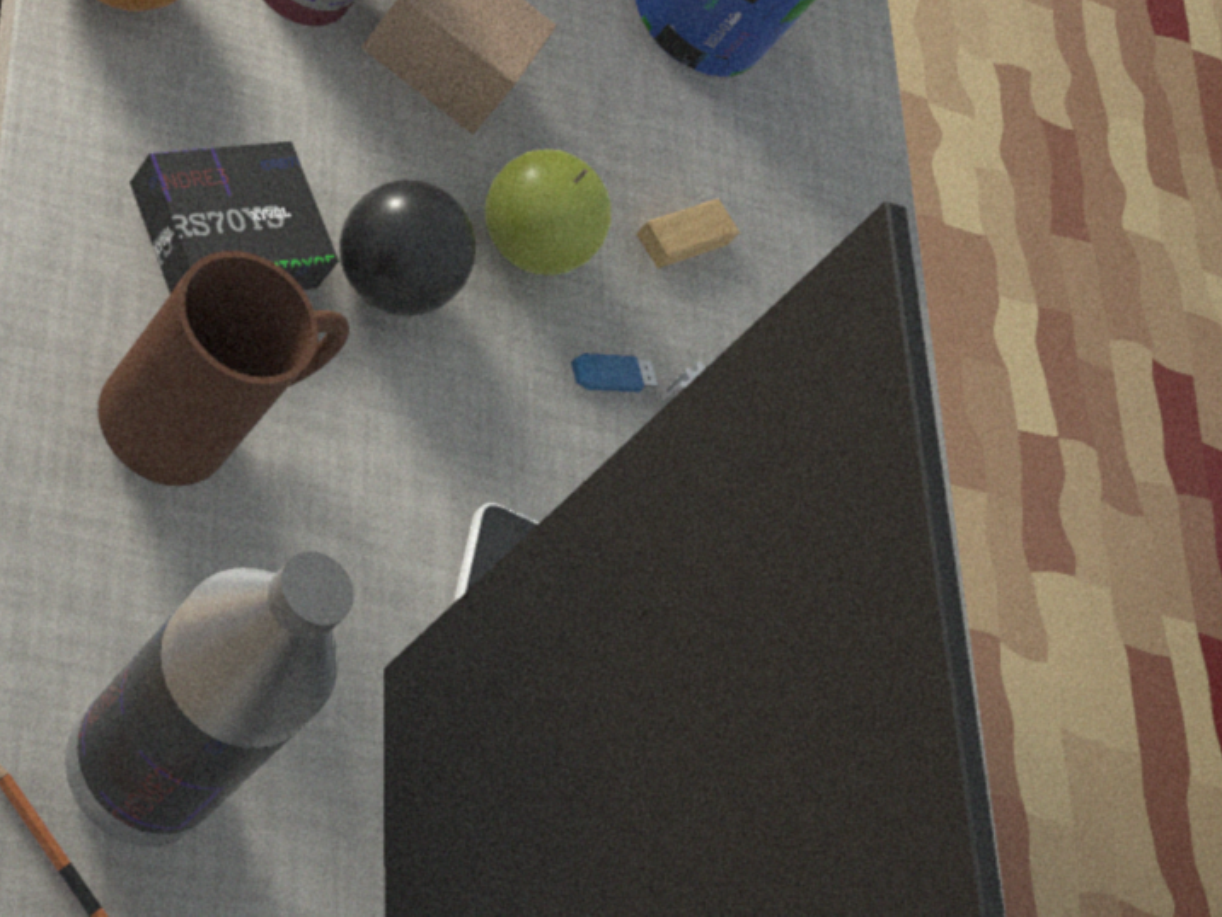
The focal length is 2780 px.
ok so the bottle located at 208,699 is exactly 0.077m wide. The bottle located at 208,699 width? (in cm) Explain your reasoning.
True size ≈ 7.7 cm, as given
There's nothing to calculate: the width is 7.7 cm.
